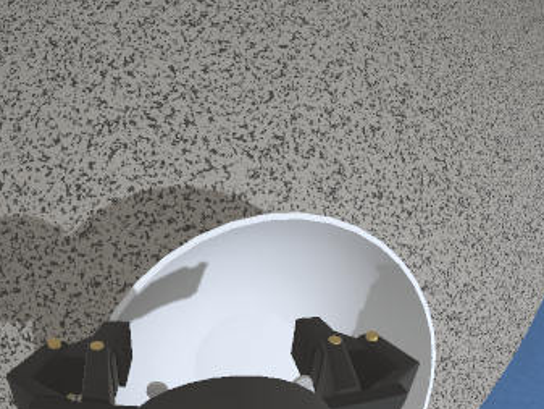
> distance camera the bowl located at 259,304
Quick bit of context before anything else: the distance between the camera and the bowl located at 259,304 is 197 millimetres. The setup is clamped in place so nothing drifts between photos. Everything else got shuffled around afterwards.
197 millimetres.
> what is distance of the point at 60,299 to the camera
166 millimetres.
